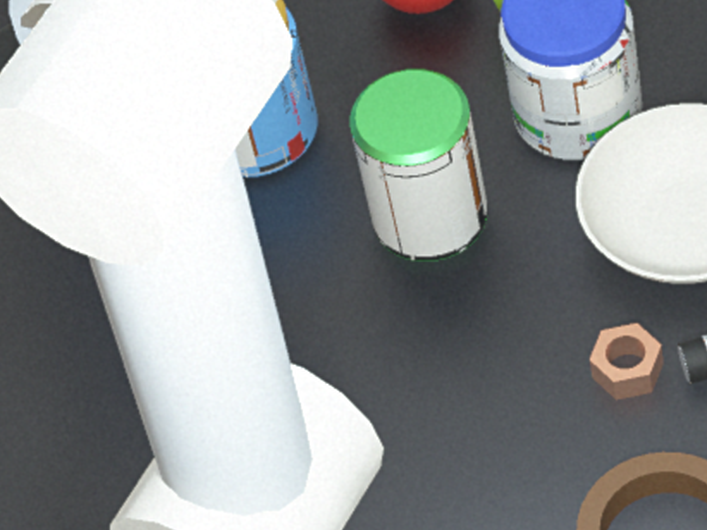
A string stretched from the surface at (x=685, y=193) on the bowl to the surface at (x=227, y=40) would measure 2.2ft.
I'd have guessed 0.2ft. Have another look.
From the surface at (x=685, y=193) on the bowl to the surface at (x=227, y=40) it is 2.2ft.
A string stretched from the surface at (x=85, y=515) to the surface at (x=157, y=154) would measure 2ft.
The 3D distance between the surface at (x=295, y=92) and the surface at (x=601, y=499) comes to 1.1ft.
